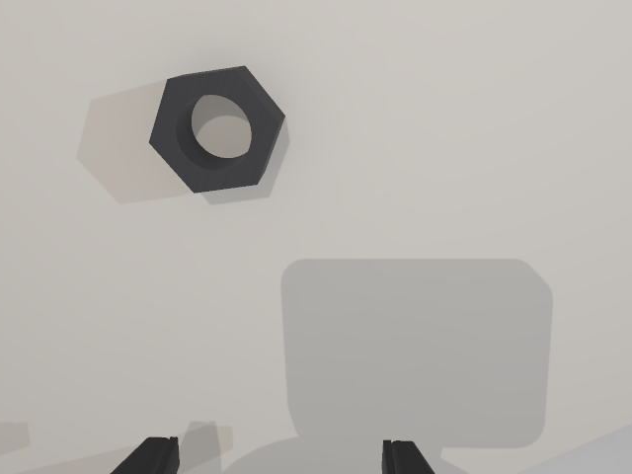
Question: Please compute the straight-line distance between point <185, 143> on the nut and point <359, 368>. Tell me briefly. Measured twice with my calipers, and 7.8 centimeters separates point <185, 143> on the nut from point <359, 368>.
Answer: Taking depth into account, point <185, 143> on the nut and point <359, 368> are 7.8 centimeters apart.

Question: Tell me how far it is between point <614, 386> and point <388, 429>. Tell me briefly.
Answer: Measured point to point, point <614, 386> and point <388, 429> are 6.6 centimeters apart.

